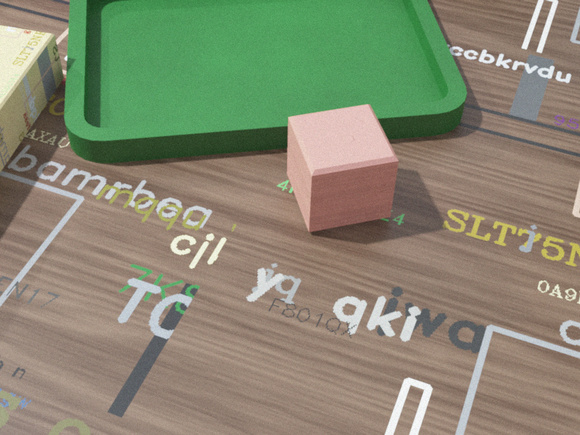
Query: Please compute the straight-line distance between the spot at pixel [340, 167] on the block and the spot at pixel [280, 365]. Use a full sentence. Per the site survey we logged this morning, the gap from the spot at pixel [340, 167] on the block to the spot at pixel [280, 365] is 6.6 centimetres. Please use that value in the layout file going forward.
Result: The straight-line distance between the spot at pixel [340, 167] on the block and the spot at pixel [280, 365] is 6.6 centimetres.
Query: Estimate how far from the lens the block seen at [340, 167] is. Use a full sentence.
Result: The z-distance from the camera to the block seen at [340, 167] is 27.6 centimetres.
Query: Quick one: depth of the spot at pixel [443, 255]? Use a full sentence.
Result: The camera sees the spot at pixel [443, 255] at a depth of 29 centimetres.
